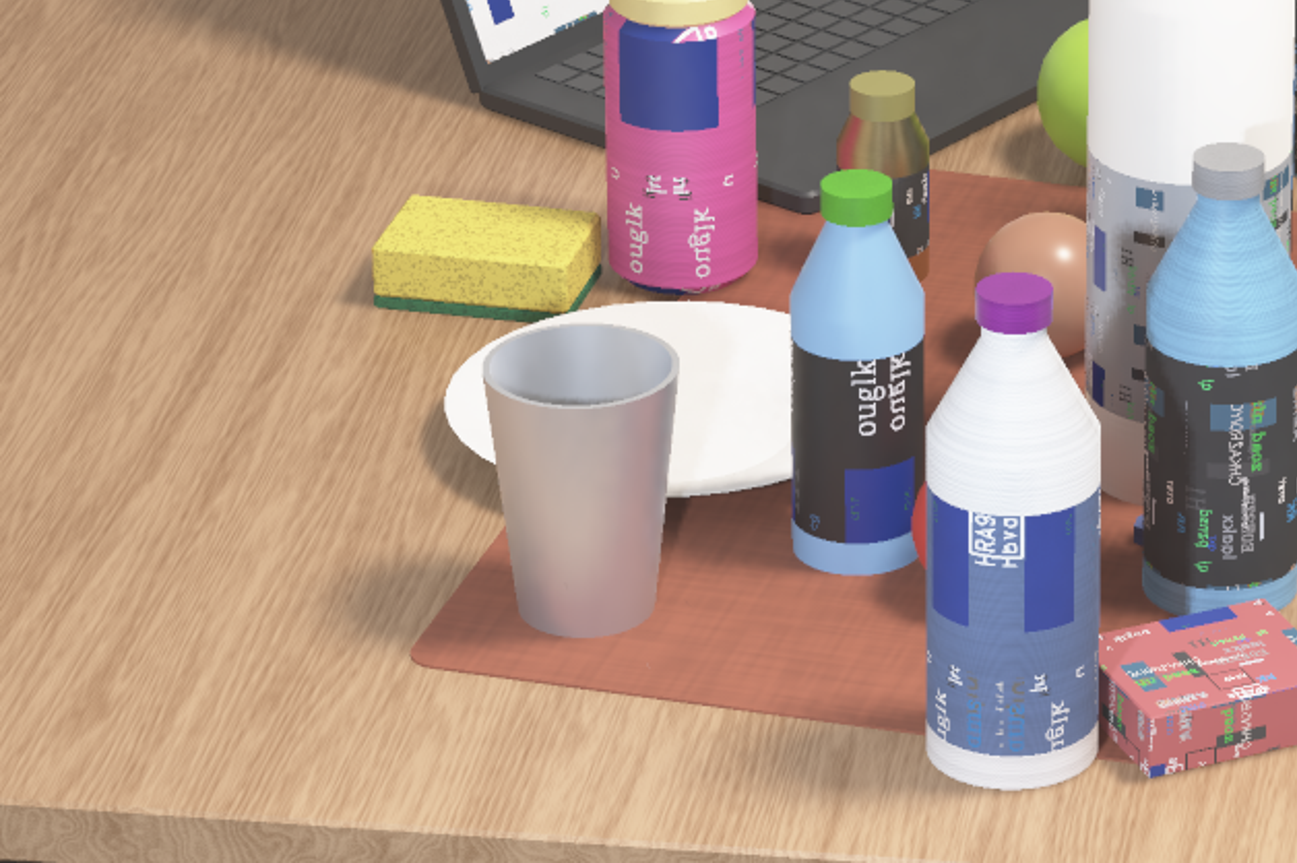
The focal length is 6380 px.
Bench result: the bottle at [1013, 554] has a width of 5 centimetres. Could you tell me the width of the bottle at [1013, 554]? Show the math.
Physical span = 5.0 cm (given)
There's nothing to calculate: the width is 5.0 cm.
